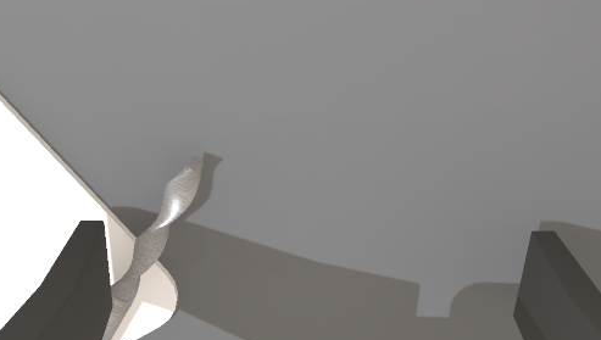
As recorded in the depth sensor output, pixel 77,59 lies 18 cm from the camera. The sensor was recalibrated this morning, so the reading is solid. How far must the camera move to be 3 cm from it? 15 cm
